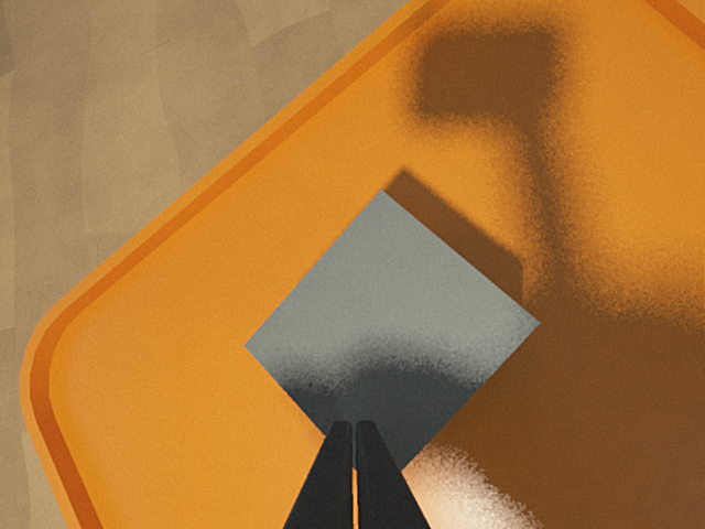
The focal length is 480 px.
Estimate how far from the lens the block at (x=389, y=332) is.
12.2 centimeters
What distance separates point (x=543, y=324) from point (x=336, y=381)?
8.6 centimeters
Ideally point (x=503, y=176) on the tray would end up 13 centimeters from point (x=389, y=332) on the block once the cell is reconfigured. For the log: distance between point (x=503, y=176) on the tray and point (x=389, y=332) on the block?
9.3 centimeters
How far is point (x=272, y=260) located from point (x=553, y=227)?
11.2 centimeters
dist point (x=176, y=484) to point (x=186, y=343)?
5.8 centimeters
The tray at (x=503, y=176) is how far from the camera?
18.3 centimeters
